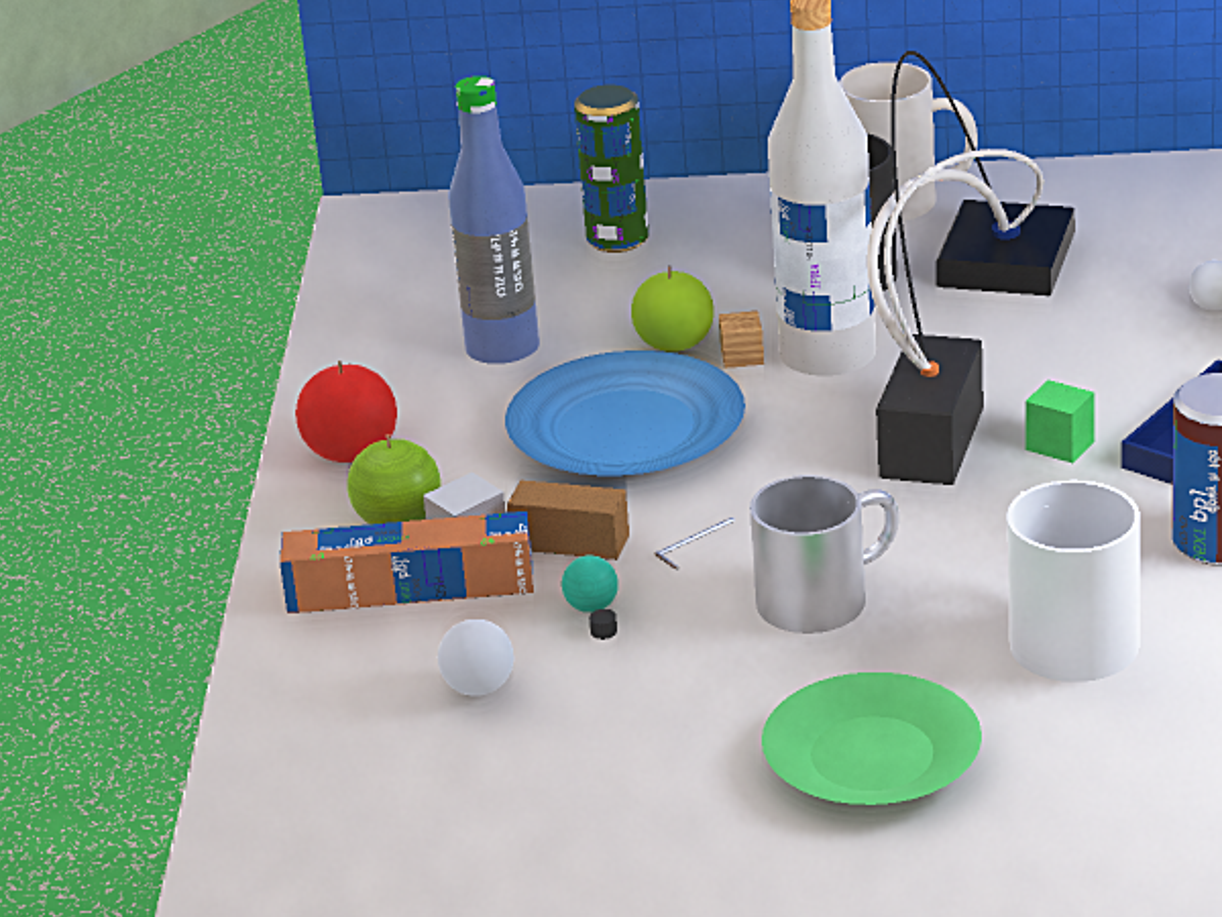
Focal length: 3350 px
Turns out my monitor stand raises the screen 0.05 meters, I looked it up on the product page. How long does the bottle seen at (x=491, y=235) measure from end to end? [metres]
0.24 meters
